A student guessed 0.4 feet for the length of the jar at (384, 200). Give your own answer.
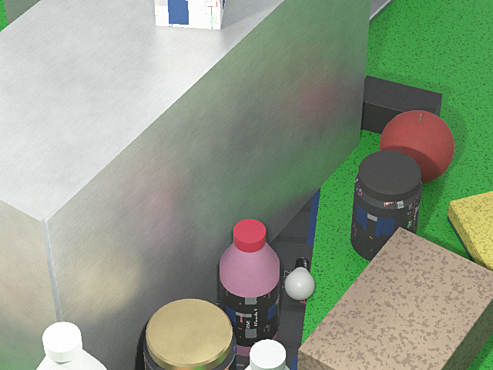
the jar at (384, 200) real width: 0.2 feet.
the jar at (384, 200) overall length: 0.3 feet.
